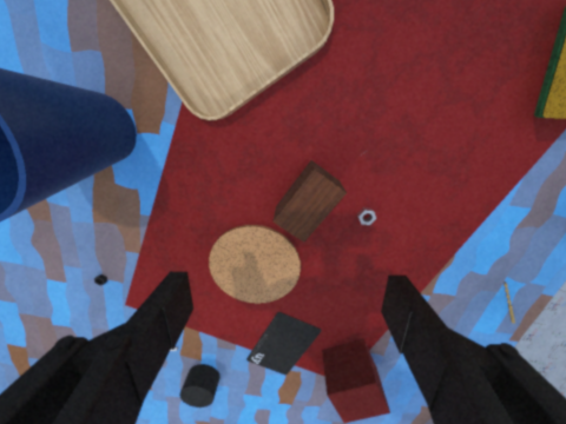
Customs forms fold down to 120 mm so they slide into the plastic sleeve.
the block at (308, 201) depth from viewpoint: 175 mm
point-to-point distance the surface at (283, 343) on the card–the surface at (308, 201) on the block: 185 mm
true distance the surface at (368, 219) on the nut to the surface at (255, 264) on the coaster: 111 mm
